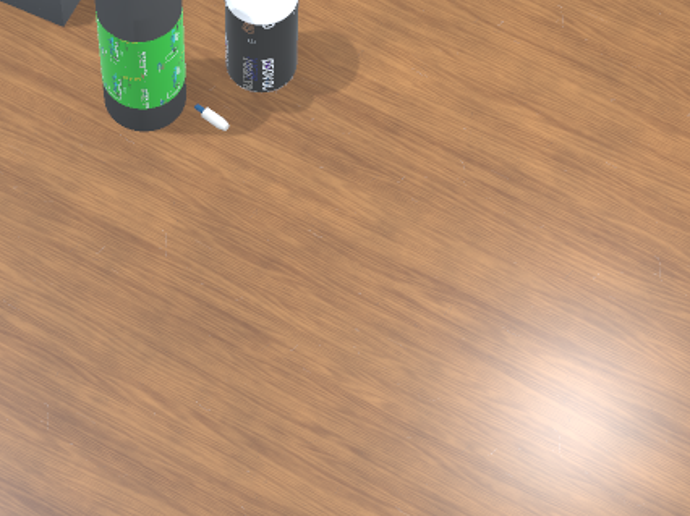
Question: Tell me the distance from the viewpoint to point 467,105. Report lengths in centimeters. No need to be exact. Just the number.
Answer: 246

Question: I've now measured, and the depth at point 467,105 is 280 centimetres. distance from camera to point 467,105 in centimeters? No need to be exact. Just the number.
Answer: 280

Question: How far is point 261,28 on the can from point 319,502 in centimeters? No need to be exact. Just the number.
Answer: 48

